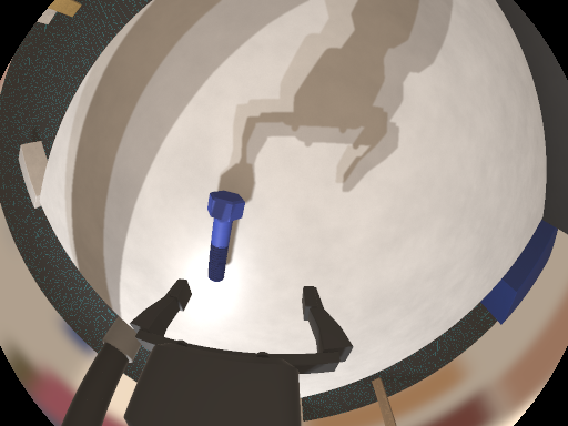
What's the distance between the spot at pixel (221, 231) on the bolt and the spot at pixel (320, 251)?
89mm
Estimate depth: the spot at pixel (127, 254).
174mm
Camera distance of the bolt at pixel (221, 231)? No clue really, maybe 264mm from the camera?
143mm
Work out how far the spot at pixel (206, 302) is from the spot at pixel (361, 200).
195mm
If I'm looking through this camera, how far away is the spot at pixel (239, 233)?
166mm
